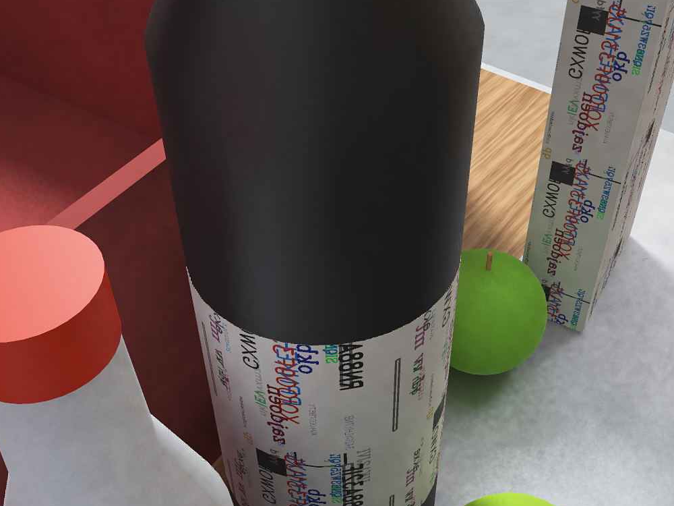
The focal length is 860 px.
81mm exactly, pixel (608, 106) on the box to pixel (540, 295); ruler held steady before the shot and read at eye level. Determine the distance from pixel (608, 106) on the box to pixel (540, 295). Using the given value, 81mm.
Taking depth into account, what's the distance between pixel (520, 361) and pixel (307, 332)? 167mm
